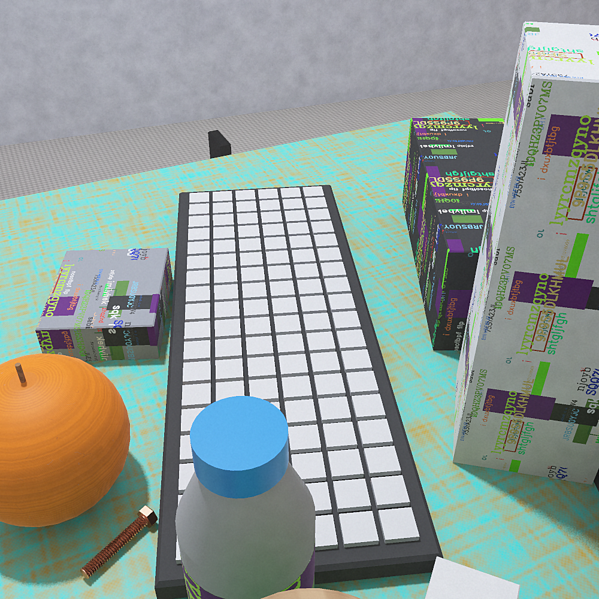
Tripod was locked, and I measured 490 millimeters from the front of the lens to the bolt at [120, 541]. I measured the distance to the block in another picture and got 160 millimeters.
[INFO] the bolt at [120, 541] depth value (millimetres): 490
